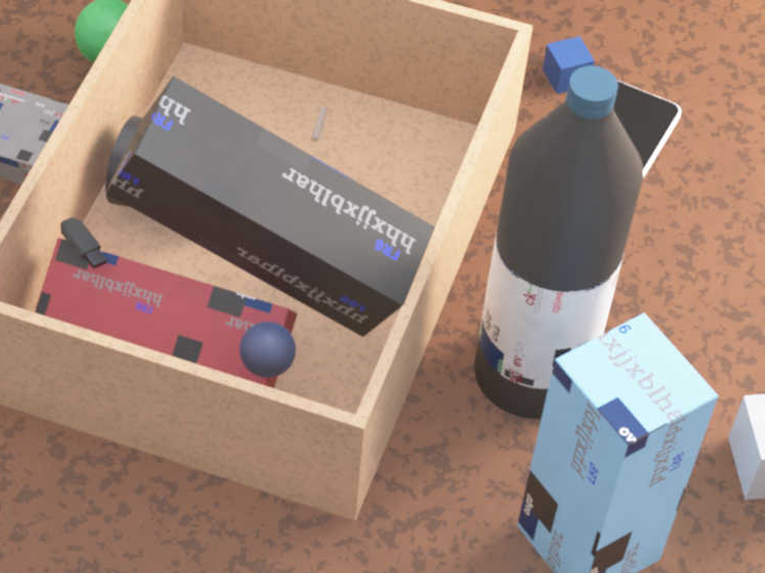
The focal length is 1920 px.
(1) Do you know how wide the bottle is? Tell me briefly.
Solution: 0.3 feet
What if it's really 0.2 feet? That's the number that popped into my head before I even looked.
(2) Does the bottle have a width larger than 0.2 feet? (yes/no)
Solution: Yes.
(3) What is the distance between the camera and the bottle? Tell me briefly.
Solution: Estimated at 4.1 feet.
